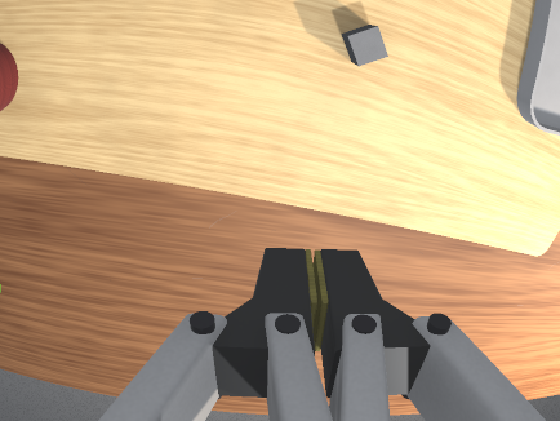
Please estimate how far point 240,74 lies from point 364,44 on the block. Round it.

3in

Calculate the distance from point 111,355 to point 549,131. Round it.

20in

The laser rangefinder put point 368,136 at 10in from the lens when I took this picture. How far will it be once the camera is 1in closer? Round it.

9in

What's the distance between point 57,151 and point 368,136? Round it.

9in

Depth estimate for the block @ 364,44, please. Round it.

8in

